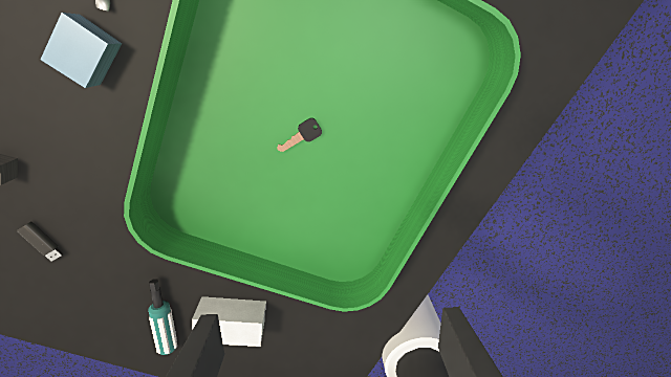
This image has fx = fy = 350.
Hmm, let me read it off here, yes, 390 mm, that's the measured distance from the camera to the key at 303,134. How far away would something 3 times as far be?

1170 mm

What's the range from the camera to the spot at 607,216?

1427 mm

